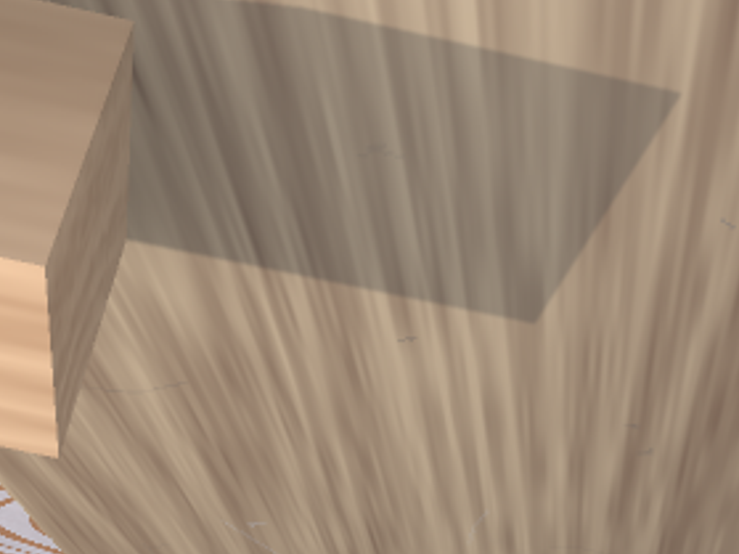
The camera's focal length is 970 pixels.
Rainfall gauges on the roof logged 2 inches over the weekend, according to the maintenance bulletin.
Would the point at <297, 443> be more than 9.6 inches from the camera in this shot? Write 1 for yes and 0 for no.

0

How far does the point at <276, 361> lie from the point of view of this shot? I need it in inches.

~6.3 inches.

